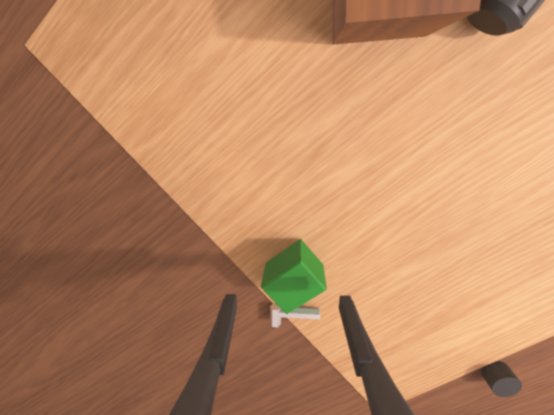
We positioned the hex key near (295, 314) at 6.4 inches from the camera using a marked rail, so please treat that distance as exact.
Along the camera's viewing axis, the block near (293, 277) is 5.2 inches out.
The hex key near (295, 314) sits 6.4 inches from the camera.
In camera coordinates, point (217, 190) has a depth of 5.7 inches.
